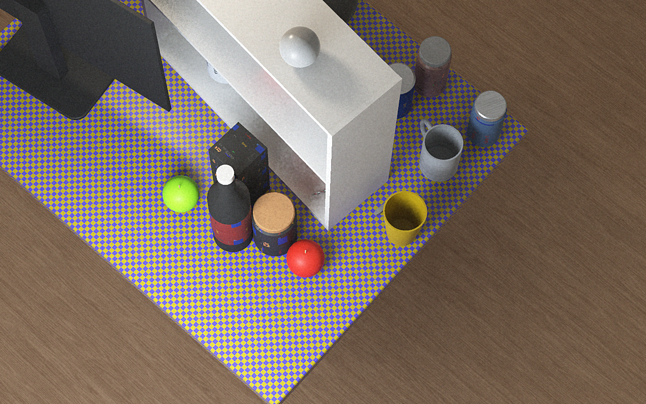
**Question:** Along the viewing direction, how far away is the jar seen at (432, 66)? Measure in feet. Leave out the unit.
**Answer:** 9

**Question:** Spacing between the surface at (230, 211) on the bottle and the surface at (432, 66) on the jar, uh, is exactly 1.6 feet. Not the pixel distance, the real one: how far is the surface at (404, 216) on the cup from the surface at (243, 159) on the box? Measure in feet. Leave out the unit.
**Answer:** 1.2

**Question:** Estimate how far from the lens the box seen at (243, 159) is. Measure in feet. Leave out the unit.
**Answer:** 8.6

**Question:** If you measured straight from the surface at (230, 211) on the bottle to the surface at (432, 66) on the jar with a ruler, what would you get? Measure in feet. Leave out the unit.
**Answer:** 1.6

